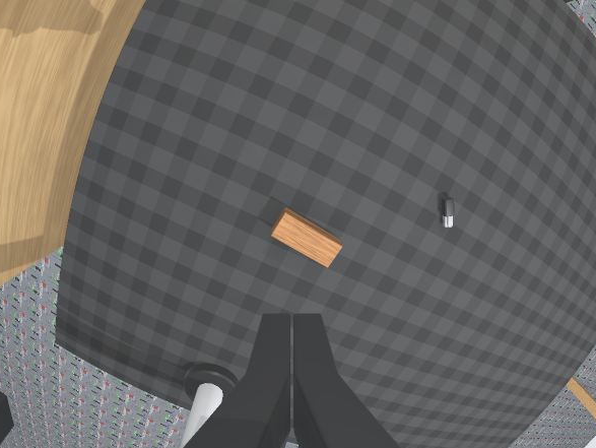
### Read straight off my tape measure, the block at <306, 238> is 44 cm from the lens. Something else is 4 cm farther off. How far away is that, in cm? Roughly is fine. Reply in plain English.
That would be 48 cm.

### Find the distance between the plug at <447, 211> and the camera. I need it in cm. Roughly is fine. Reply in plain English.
46 cm.

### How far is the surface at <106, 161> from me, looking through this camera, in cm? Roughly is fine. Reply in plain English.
The depth is 43 cm.

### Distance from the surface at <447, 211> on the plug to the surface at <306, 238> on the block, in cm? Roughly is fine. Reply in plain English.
It comes to 22 cm.

